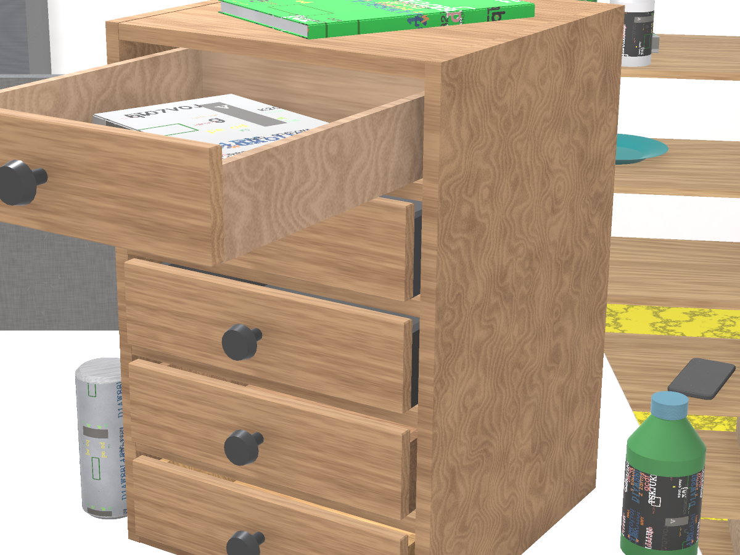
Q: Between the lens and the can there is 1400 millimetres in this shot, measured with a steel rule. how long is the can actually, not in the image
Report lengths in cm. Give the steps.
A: Distance ≈ 140.0 cm (as stated)
Opposite edges: (97, 358), (104, 519)
Size in the image = √((104 − 97)² + (519 − 358)²) = 161 px
Focal length ≈ 1570 px
Actual size = distance × size in the image ÷ focal length = 140.0 × 161 ÷ 1570 = 14.4 cm
